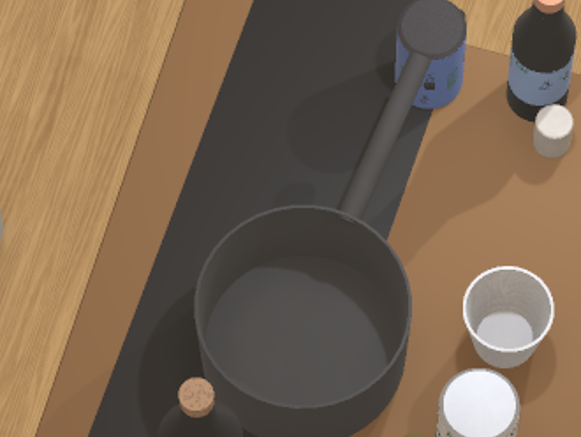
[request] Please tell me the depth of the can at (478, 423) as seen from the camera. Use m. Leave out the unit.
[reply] 3.36
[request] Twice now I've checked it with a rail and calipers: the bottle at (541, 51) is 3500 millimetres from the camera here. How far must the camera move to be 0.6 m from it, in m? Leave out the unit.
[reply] 2.9
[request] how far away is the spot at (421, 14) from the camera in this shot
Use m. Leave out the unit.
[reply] 3.55
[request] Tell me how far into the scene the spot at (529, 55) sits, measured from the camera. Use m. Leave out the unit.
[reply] 3.51
